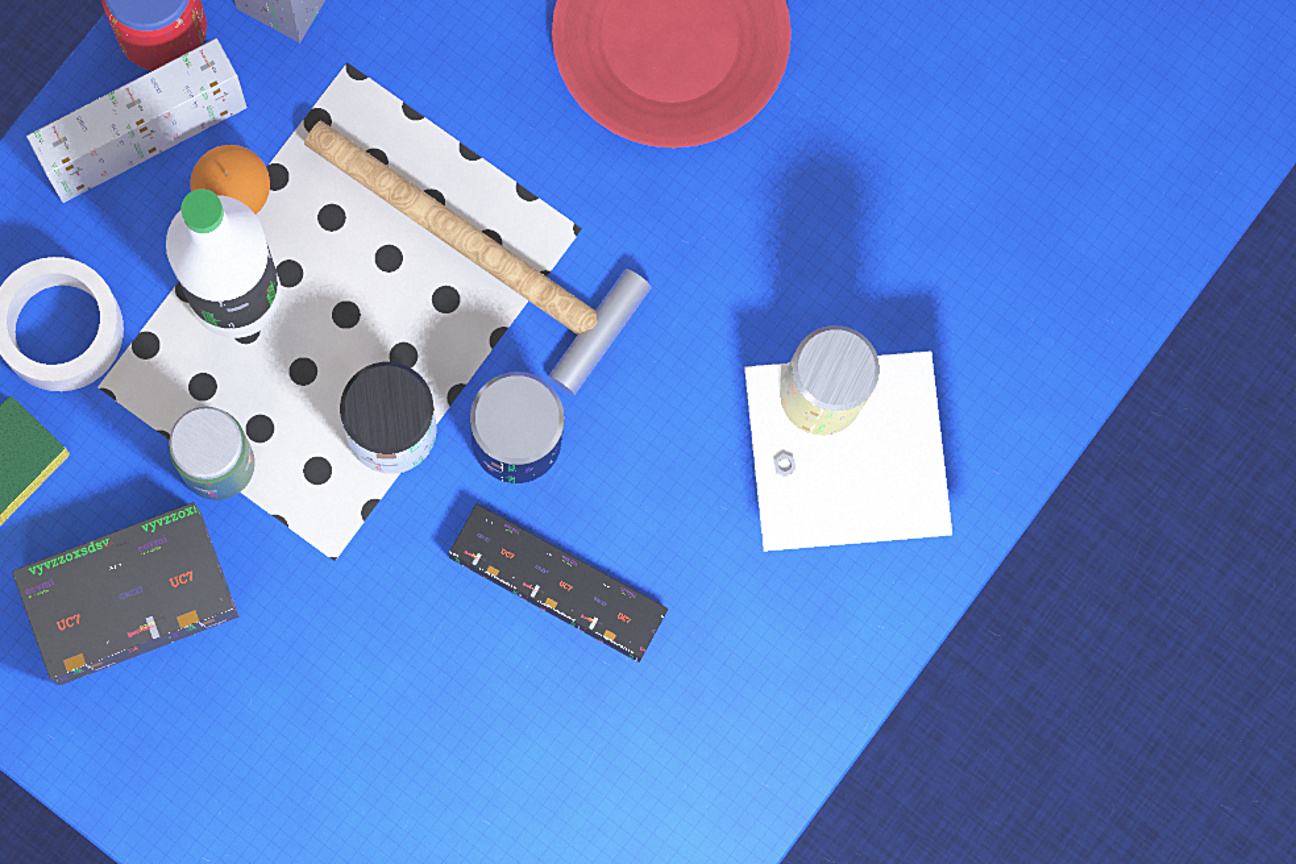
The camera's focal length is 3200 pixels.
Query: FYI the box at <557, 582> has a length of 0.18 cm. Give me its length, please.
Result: About 0.18 metres, going by the photo. Is 0.18 cm a typo?
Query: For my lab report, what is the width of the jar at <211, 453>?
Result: 0.06 metres.
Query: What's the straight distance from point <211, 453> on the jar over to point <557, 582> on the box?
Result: 0.3 metres.
